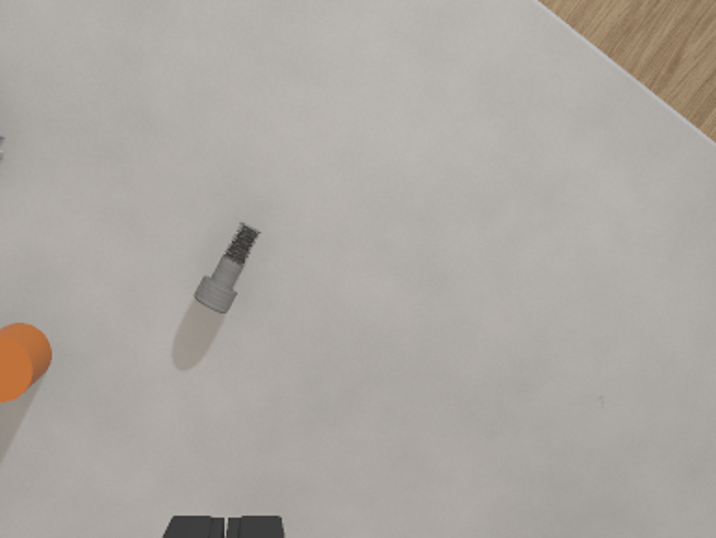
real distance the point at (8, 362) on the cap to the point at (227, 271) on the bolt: 7 cm
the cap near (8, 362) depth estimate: 23 cm
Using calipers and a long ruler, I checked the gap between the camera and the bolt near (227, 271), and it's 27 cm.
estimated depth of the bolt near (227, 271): 27 cm
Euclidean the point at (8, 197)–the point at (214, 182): 7 cm
